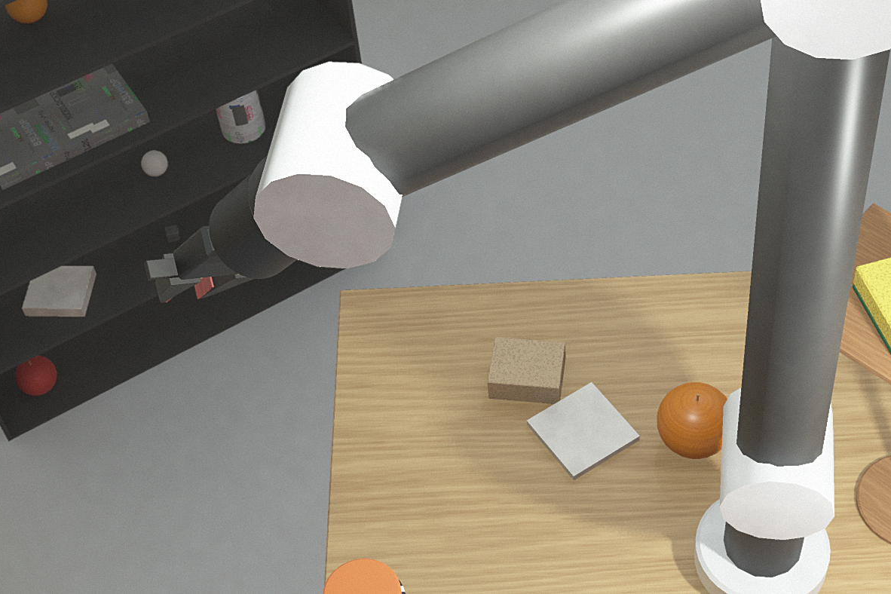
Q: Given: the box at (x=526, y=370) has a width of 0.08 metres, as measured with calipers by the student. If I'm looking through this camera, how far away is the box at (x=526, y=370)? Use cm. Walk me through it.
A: Real size = 8.0 cm (given)
Edges: (490, 367), (563, 373)
Size in pixels = √((563 − 490)² + (373 − 367)²) = 73 px
Focal length ≈ 1550 px
Distance from the camera = focal length × real size ÷ size in pixels = 1550 × 8.0 ÷ 73 = 169.9 cm
